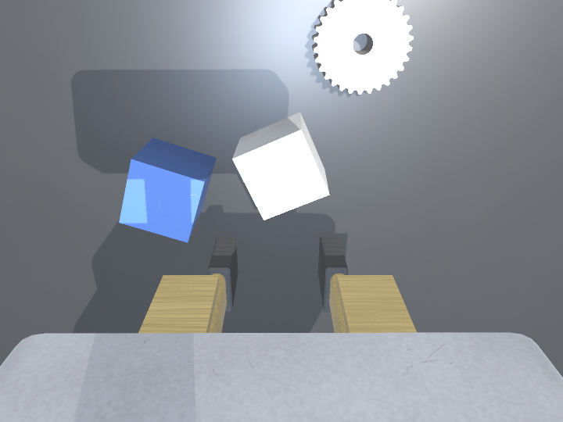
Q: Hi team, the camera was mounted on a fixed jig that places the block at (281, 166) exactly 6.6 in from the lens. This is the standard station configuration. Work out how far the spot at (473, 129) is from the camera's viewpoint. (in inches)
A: Approximately 7.4 in
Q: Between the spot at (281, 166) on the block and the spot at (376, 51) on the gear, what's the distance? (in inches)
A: Approximately 2.2 in
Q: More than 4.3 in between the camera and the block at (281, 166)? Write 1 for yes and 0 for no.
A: 1
